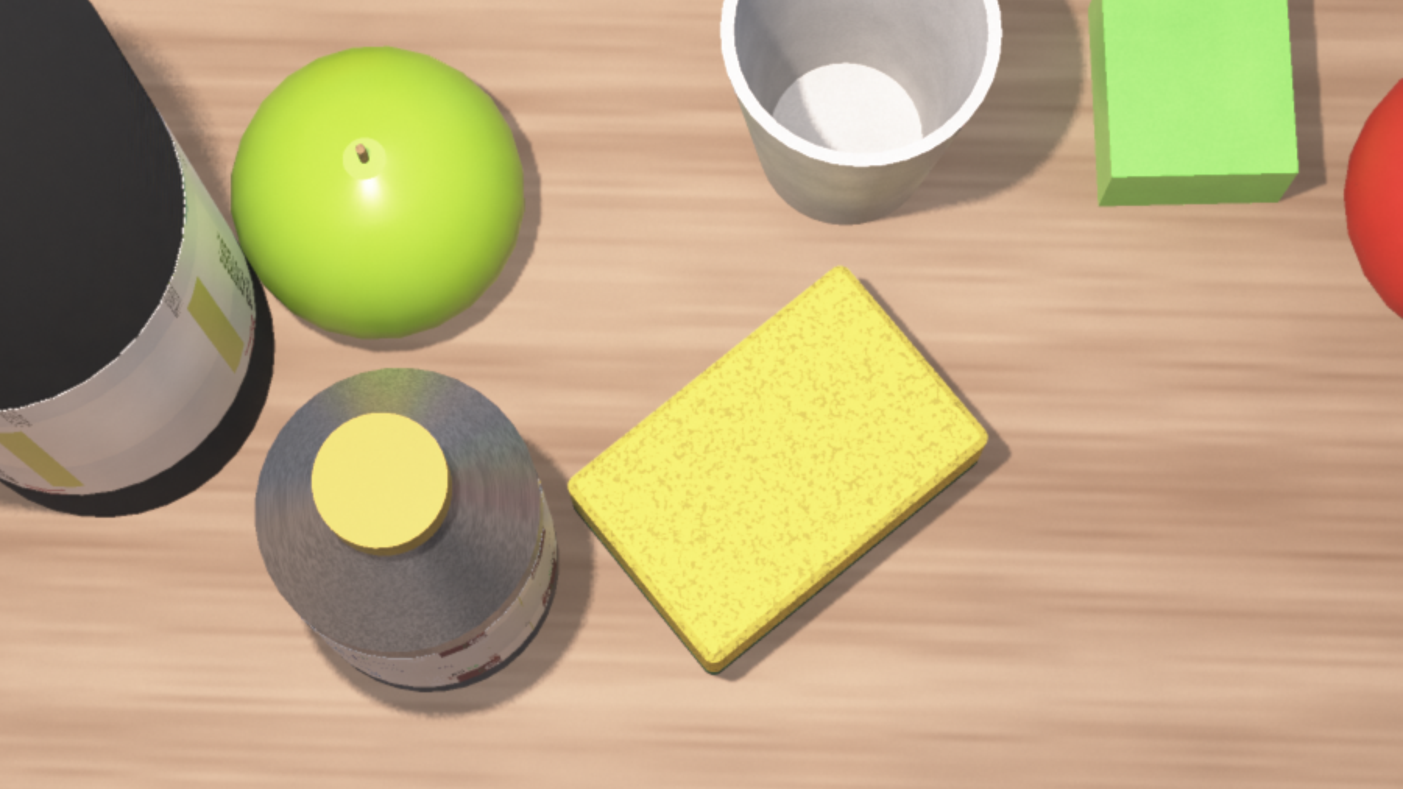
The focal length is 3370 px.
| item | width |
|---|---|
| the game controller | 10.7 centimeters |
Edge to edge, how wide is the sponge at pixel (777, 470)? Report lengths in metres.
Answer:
0.06
